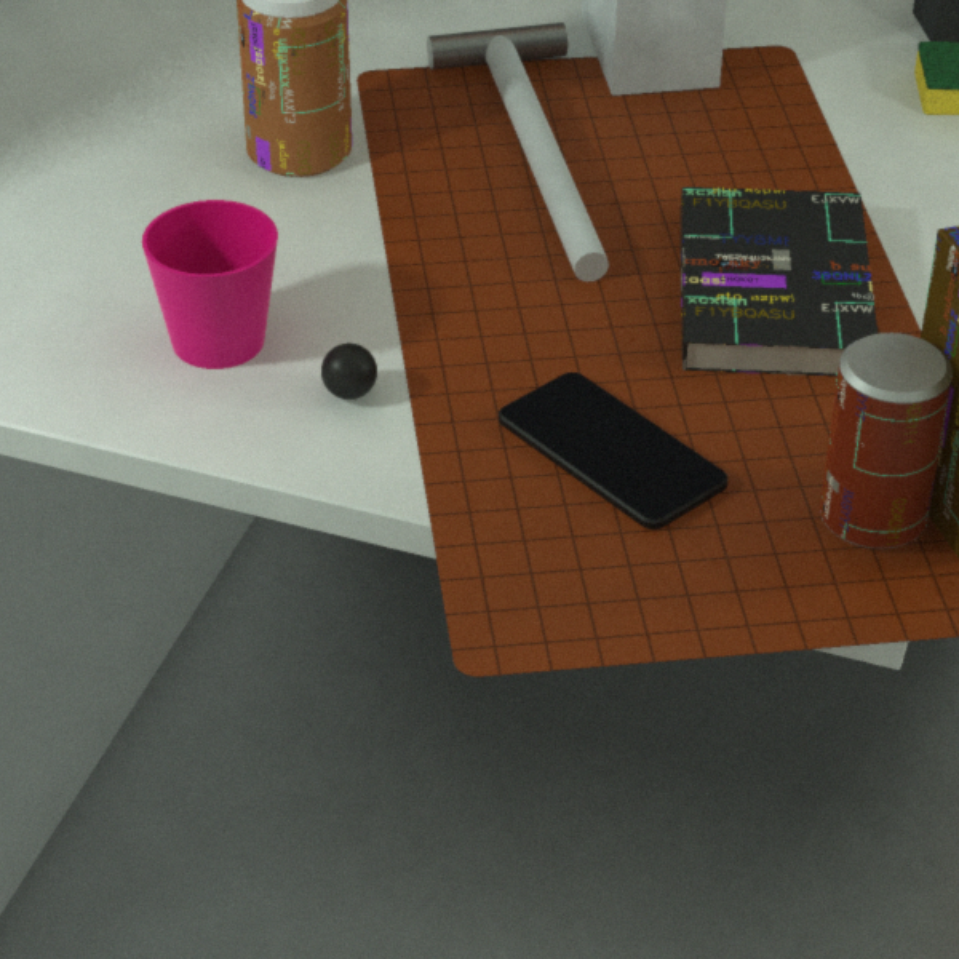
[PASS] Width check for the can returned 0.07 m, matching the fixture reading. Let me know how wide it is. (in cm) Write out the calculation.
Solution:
True span = 7.0 cm (given)
So the width is 7.0 cm.
